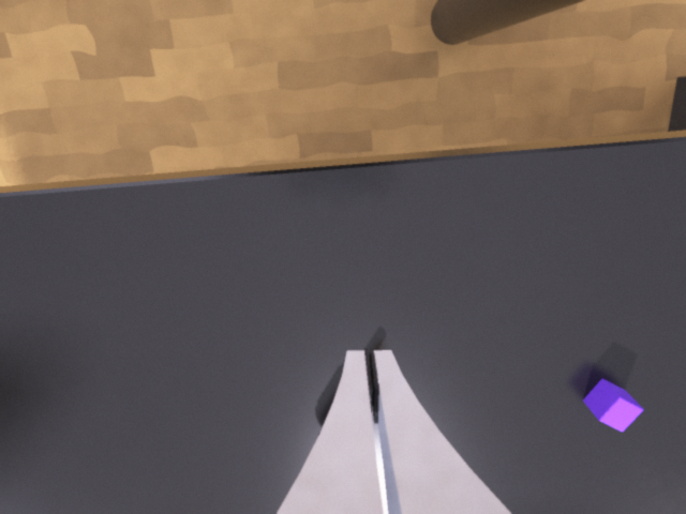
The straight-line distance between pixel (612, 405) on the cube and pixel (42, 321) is 38 cm.
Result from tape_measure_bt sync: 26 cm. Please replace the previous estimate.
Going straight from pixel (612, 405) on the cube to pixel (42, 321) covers 26 cm.
